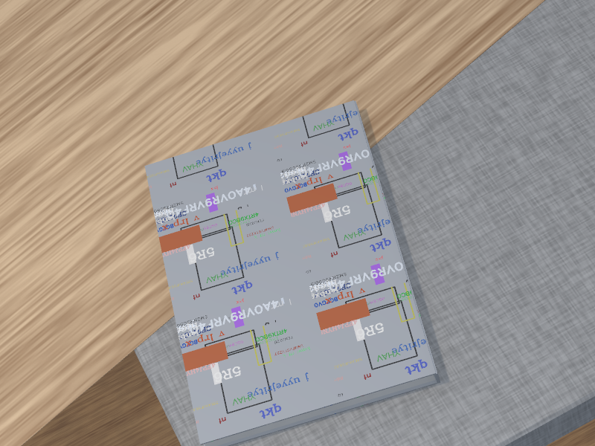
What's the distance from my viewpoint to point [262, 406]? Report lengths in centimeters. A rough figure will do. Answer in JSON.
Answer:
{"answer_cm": 97}
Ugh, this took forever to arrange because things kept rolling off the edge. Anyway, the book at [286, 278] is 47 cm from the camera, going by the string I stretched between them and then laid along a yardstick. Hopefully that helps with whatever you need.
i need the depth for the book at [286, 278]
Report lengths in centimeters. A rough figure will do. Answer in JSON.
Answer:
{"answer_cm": 47}
